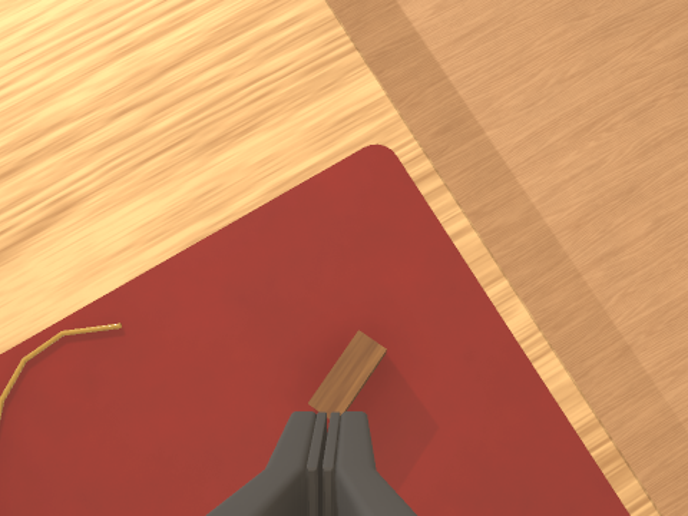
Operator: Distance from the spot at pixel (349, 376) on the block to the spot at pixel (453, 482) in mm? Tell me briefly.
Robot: About 91 millimetres apart.
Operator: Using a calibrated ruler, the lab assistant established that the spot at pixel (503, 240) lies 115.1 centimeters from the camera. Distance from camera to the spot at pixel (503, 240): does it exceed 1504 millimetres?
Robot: No.
